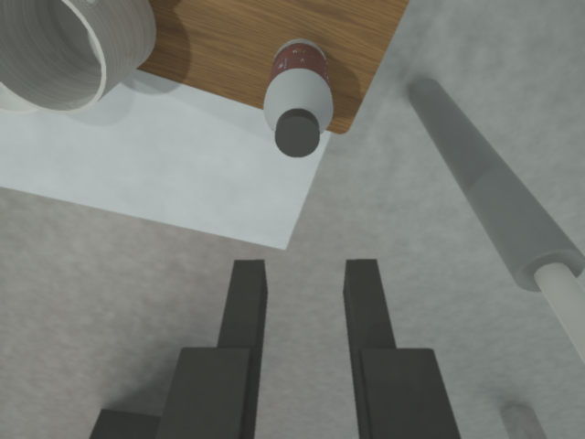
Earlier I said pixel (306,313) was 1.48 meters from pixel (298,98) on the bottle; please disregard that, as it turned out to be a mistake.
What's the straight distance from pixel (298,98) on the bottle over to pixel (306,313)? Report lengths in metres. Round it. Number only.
1.57
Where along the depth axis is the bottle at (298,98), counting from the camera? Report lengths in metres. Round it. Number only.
0.24
